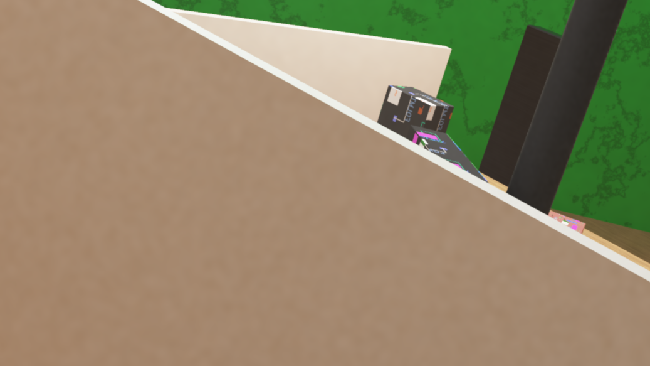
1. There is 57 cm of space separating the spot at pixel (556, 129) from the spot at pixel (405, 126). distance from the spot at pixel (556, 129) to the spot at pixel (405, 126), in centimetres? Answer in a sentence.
That's given as 57 cm.
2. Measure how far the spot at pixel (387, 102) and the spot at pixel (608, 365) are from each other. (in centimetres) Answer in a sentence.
I get 133.3 cm.
